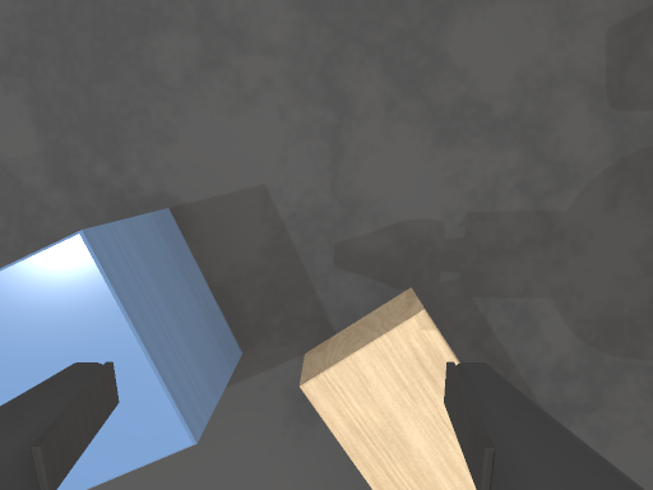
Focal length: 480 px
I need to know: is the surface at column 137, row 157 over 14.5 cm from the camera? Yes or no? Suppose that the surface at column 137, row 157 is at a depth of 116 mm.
No.
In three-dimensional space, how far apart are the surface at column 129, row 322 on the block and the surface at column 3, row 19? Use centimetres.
8.5 cm.
